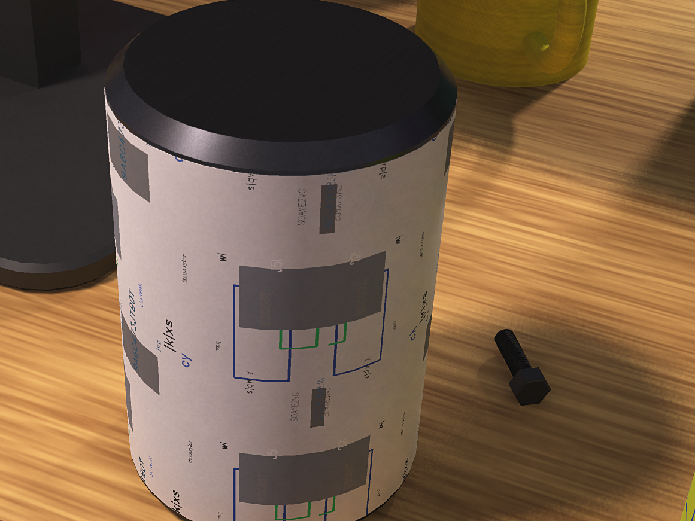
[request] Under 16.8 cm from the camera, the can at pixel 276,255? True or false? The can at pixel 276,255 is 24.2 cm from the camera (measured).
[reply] False
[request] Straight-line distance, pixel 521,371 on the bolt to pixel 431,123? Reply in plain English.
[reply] The Euclidean distance from pixel 521,371 on the bolt to pixel 431,123 measures 11.2 cm.
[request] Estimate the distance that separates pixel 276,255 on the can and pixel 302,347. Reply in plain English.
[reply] In the real scene, pixel 276,255 on the can and pixel 302,347 are separated by 2.4 cm, point to point.
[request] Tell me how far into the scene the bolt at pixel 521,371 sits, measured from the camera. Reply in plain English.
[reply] The distance between the lens and the bolt at pixel 521,371 is 33.7 cm.
